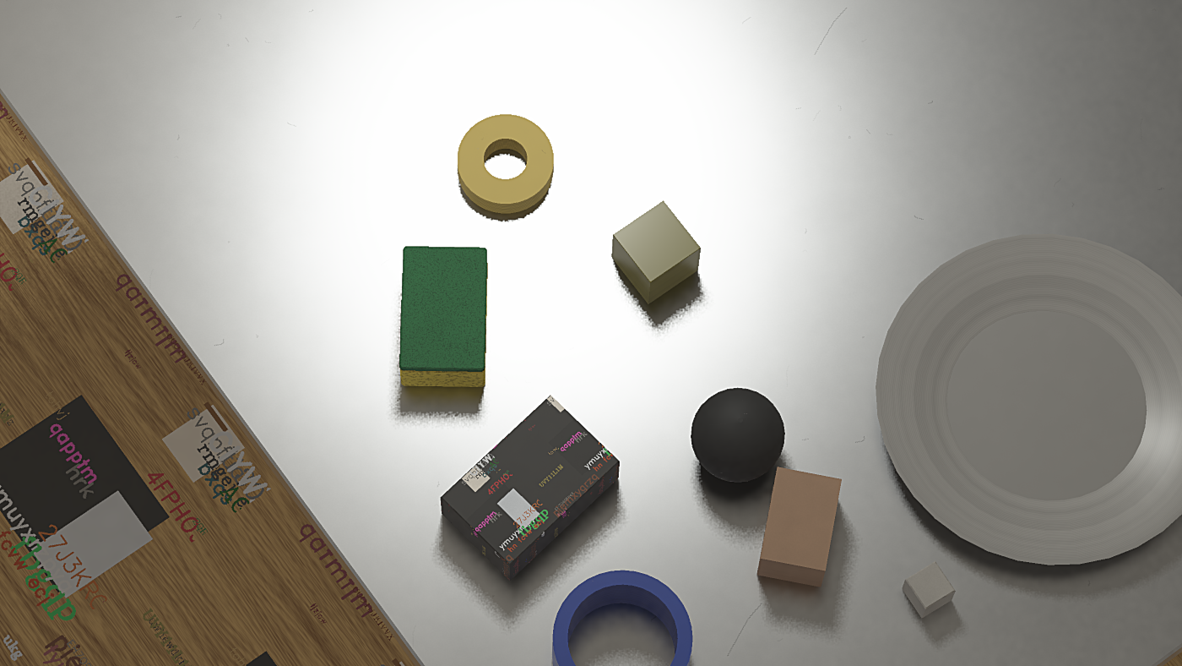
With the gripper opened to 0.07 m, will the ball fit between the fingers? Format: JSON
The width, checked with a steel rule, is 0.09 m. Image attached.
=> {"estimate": false}
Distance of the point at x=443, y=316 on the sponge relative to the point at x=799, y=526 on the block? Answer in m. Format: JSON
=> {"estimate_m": 0.41}
